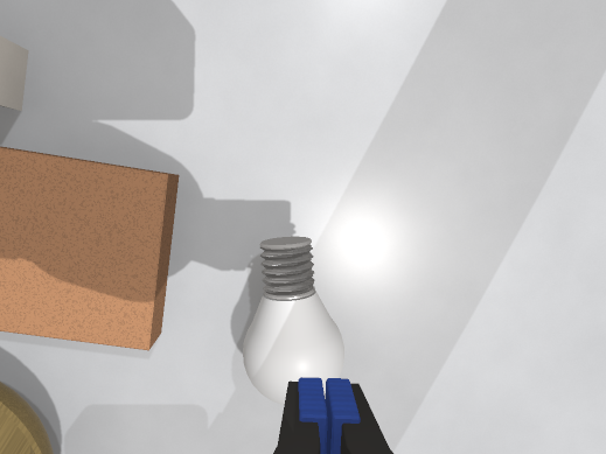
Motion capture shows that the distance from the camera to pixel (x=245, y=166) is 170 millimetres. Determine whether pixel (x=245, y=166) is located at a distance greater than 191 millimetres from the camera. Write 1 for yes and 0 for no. 0
